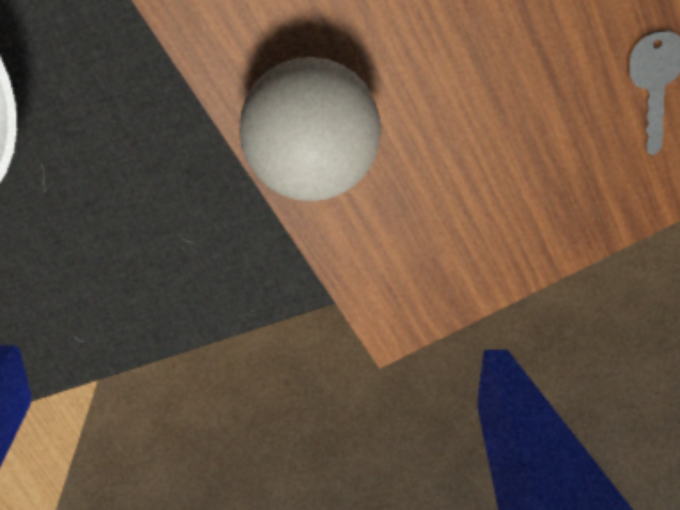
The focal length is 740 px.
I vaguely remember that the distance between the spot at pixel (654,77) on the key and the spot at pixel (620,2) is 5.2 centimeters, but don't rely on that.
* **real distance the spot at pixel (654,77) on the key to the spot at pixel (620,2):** 3.7 centimeters
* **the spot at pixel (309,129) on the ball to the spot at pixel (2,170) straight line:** 12.6 centimeters
